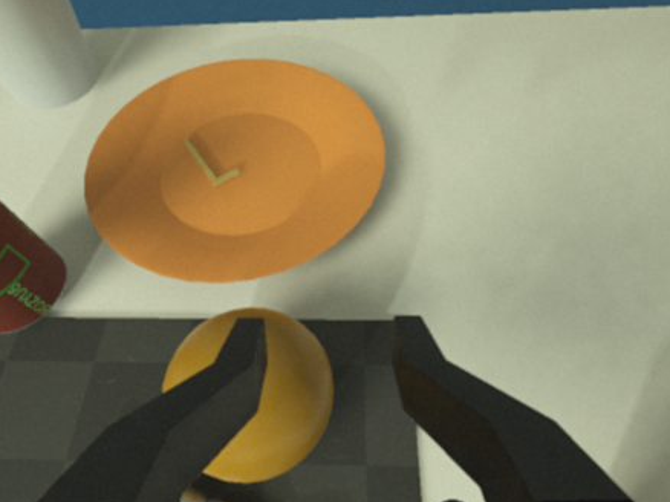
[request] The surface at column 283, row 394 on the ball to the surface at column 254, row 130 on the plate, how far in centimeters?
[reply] 20.2 cm
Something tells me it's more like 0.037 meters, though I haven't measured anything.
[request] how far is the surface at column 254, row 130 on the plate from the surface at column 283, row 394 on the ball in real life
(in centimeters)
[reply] 20.2 cm
